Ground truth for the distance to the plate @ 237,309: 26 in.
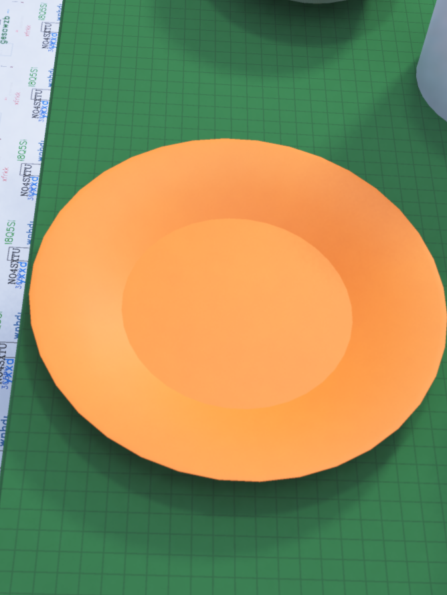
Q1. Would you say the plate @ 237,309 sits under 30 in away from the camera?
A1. Yes.

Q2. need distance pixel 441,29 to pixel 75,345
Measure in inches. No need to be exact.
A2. 14 in.

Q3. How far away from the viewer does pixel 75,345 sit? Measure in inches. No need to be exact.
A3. 24 in.

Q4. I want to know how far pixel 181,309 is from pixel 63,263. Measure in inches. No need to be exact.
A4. 3 in.

